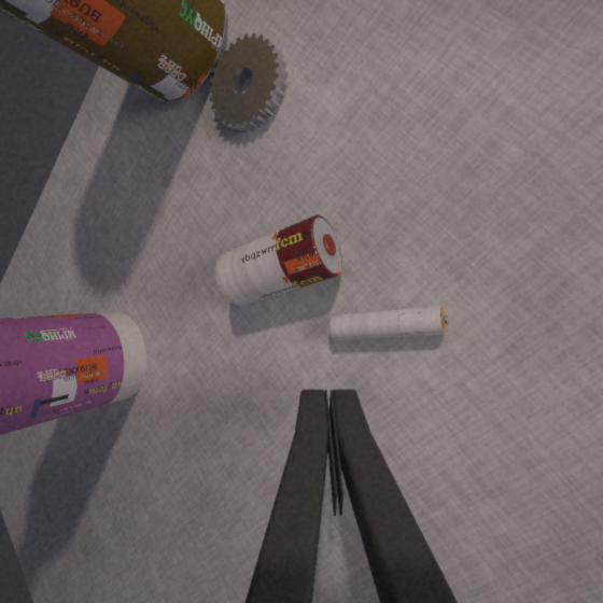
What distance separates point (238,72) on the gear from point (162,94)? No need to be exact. 5 cm
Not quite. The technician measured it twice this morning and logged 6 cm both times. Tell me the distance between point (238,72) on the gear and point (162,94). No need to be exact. 6 cm
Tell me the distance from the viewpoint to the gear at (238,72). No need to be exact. 22 cm
